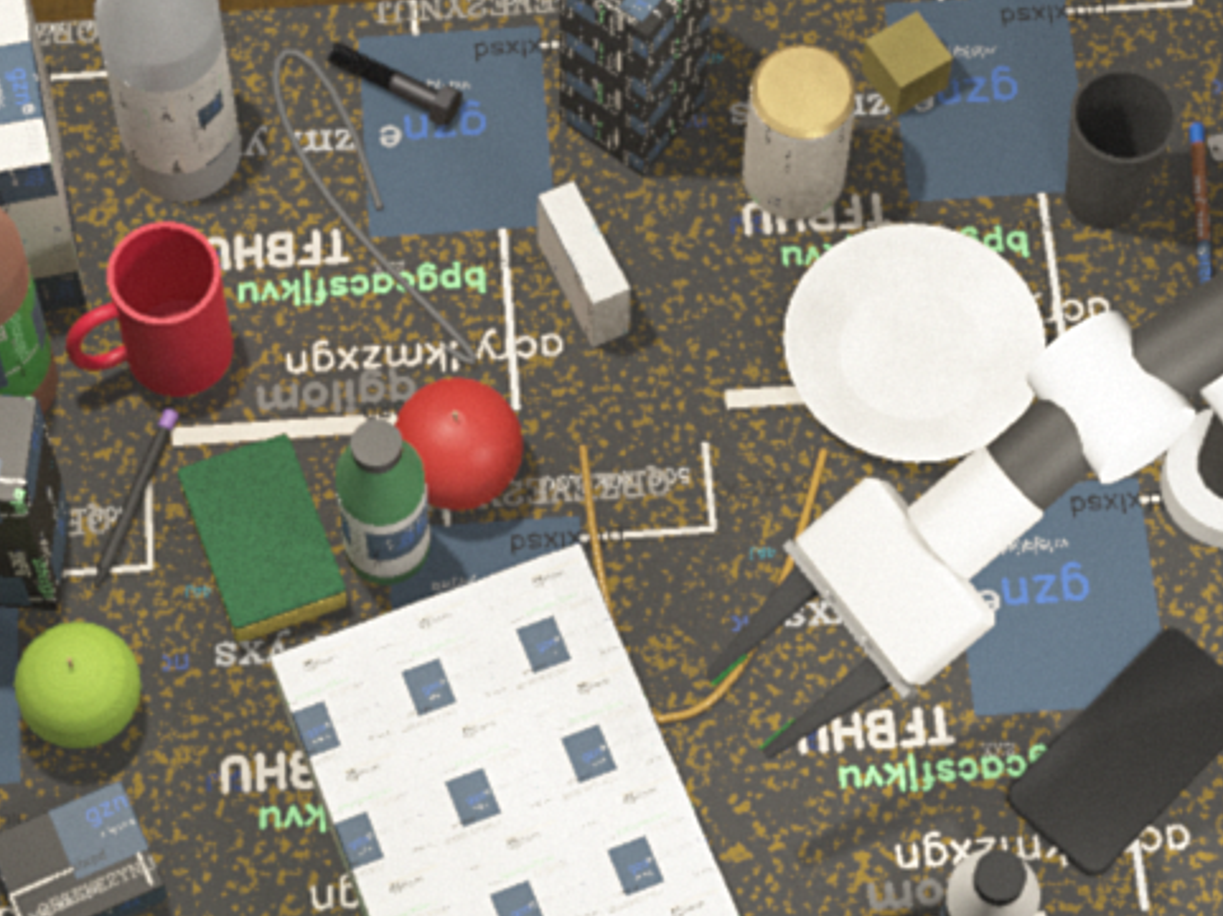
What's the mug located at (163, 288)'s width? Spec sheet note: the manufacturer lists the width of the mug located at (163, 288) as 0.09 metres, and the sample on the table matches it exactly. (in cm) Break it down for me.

Physical size = 9.0 cm (from the question)
Answer: 9.0 cm
